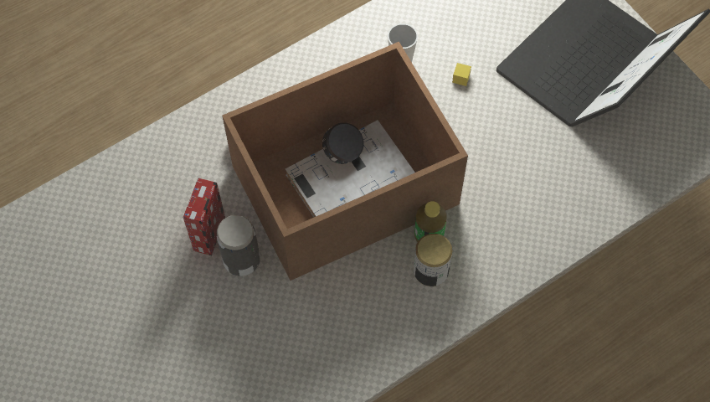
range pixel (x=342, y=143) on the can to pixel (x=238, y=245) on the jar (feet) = 1.1
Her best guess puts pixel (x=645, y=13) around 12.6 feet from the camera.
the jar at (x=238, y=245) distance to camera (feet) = 7.6
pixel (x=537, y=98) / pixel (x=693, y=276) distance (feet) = 2.8
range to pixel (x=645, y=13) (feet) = 11.5
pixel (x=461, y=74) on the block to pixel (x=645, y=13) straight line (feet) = 3.7
